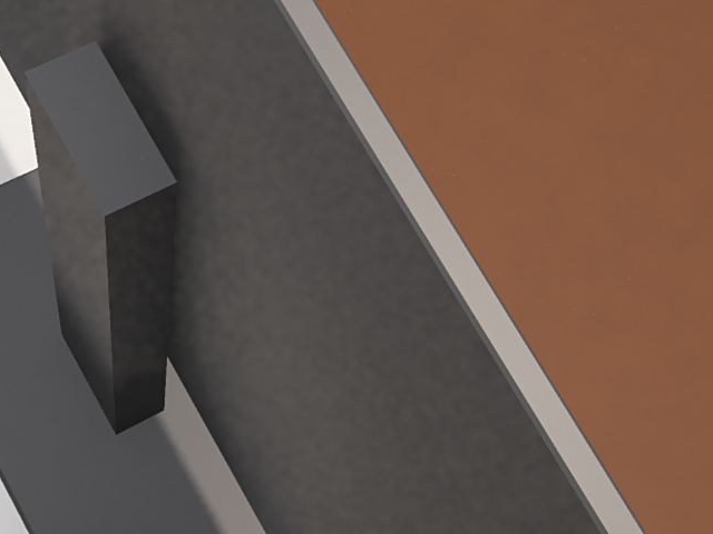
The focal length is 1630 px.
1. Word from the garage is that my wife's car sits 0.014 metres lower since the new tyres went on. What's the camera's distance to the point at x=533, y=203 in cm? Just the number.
184.8
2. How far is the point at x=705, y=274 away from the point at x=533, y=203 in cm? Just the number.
21.1
